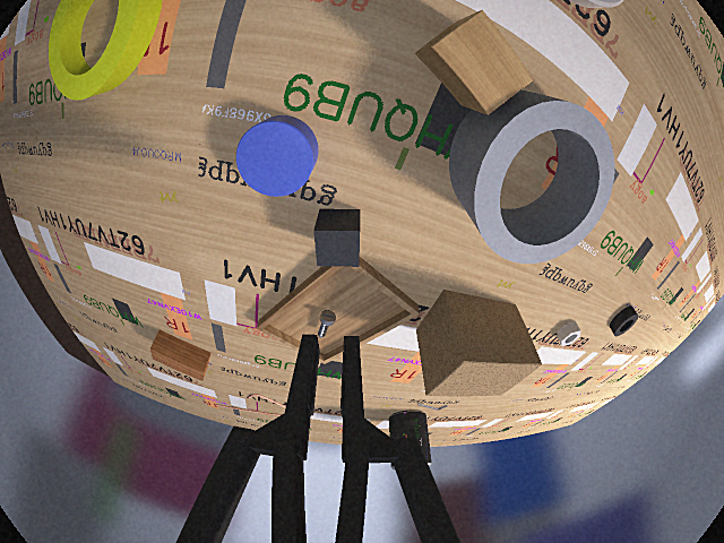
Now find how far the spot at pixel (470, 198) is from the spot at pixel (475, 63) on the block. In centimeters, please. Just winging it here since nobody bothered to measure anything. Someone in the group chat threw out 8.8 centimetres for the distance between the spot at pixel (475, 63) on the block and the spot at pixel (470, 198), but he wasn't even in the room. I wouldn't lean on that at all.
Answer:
7.2 centimetres.
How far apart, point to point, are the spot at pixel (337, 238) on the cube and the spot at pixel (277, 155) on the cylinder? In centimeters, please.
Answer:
6.3 centimetres.
